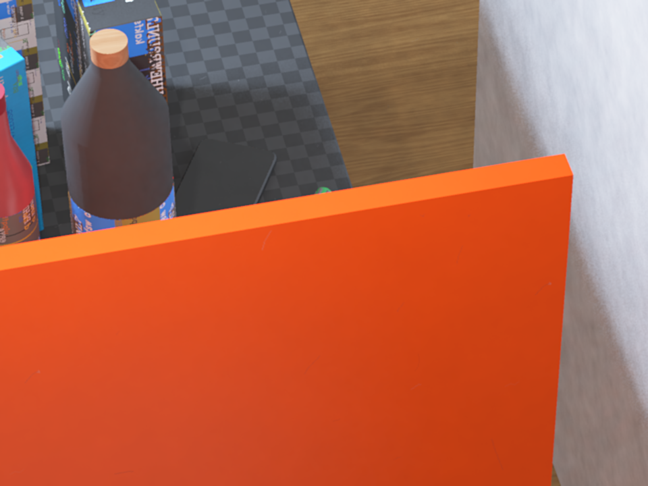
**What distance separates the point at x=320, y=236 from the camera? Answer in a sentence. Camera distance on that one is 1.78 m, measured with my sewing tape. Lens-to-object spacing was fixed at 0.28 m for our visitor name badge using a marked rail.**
Relative to the camera, the point at x=320, y=236 sits at a depth of 1.78 m.

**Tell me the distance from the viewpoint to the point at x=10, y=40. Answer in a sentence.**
The camera depth at the point at x=10, y=40 is 2.49 m.

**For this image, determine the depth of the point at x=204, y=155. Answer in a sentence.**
The point at x=204, y=155 is at a depth of 2.6 m.

